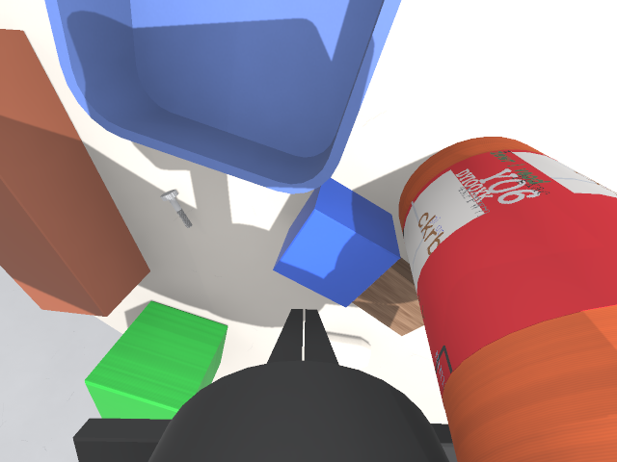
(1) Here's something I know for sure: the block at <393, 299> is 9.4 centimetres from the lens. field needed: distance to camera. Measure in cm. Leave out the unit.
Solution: 9.4
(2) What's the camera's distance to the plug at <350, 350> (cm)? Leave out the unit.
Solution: 12.2
